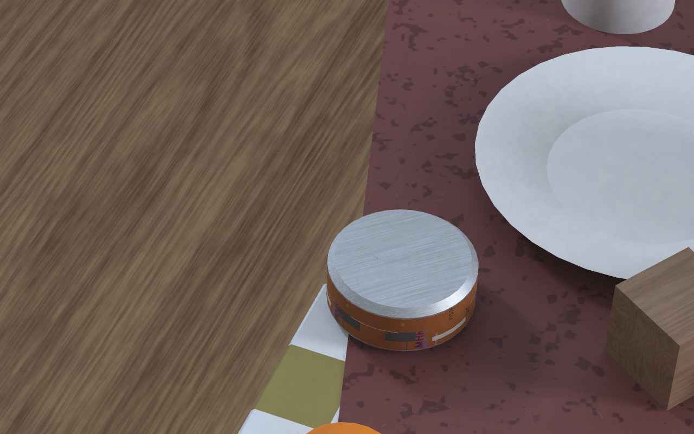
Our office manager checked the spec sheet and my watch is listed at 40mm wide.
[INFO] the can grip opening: 83mm.
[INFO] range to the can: 1166mm.
